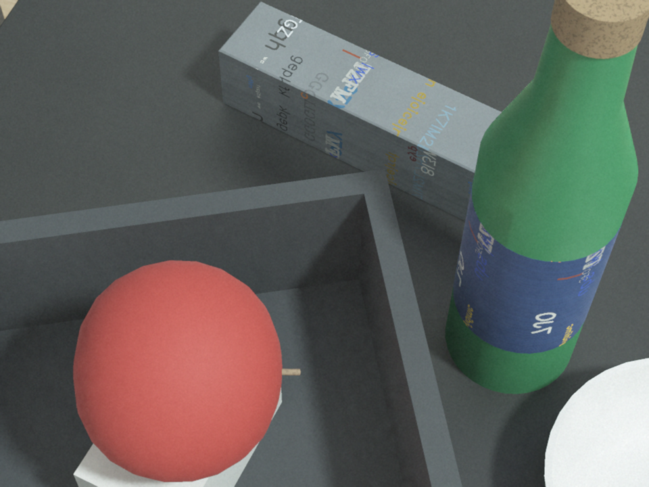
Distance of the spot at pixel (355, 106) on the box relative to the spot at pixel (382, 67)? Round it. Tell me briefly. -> Roughly 3 centimeters.
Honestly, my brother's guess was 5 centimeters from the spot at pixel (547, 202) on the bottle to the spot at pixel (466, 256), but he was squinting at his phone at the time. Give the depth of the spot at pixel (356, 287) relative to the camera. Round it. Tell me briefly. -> Looks like 60 centimeters.
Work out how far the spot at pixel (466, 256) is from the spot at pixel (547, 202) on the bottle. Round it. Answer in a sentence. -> It's about 7 centimeters.
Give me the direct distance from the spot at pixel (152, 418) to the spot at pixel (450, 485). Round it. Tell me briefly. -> Estimated: 12 centimeters.
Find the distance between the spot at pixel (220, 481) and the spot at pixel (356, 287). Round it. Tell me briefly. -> About 13 centimeters, straight-line.
